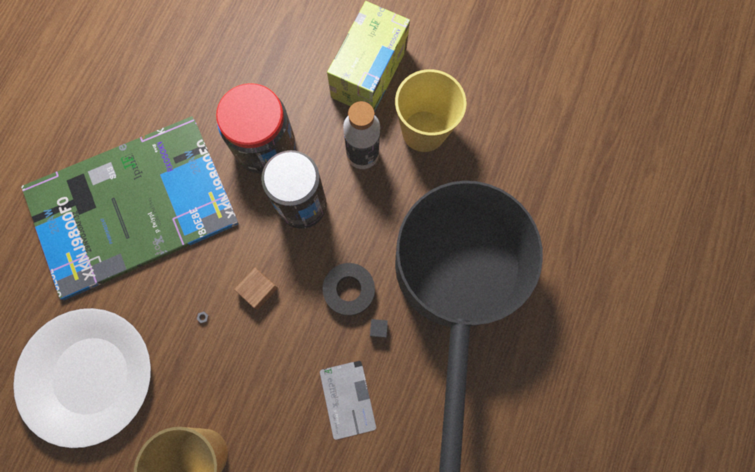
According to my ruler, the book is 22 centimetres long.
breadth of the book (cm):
15.2
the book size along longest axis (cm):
22
